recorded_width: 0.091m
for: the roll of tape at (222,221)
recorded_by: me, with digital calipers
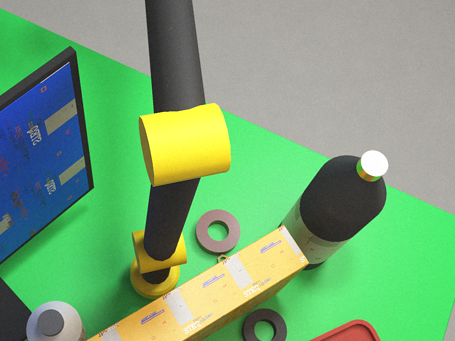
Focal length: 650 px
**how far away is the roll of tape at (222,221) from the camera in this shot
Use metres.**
1.334m

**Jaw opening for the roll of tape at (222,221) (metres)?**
0.091m

